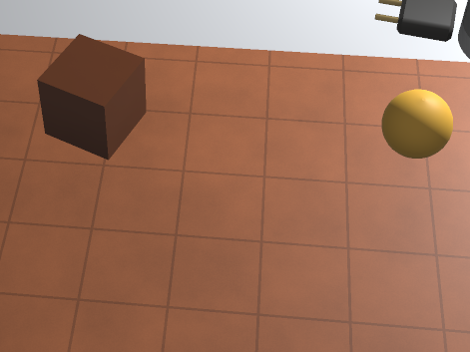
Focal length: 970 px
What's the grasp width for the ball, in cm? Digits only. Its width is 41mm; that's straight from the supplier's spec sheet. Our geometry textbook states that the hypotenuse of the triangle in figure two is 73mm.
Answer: 4.1
